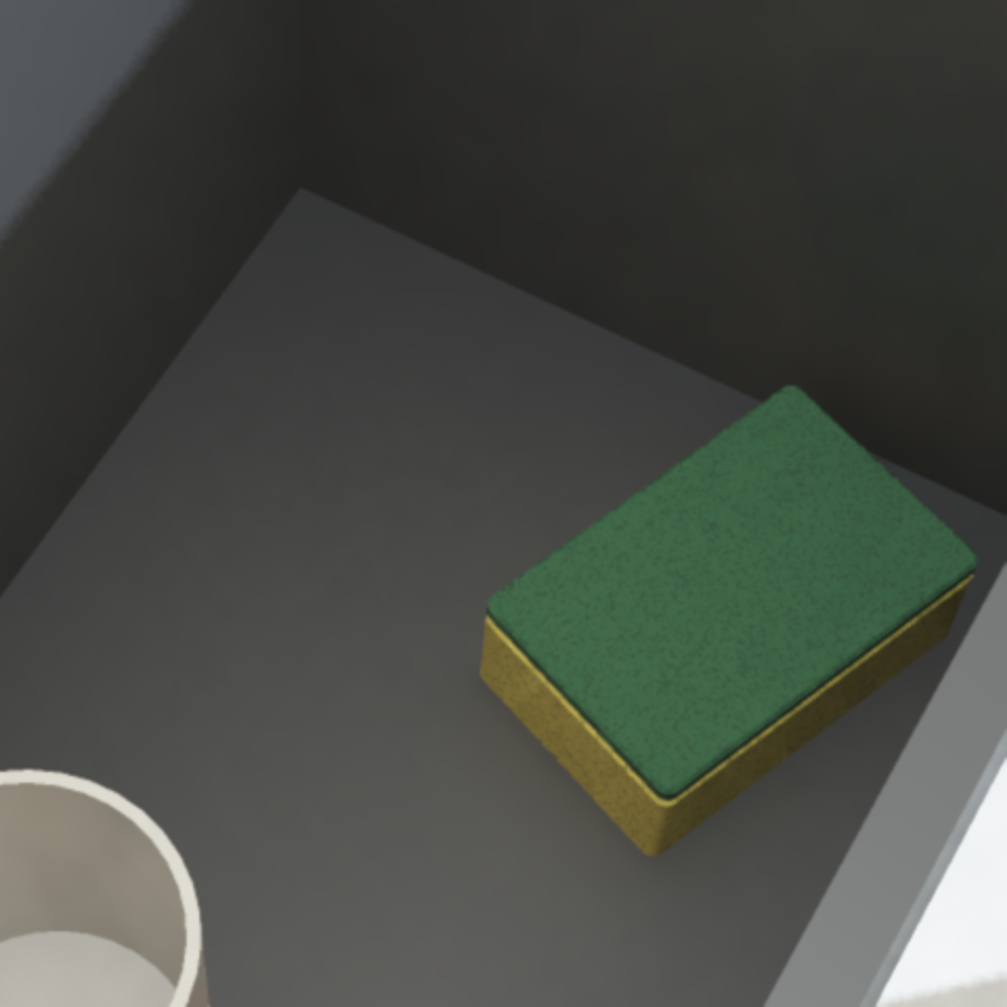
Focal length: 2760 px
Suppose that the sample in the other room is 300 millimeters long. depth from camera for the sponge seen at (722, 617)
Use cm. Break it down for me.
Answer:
True span ≈ 11.1 cm
Edges: (546, 748), (897, 481)
Apparent span = √((897 - 546)² + (748 - 481)²) = 441 px
Distance = focal length · true span / apparent span = 2760 · 11.1 / 441 = 69.5 cm
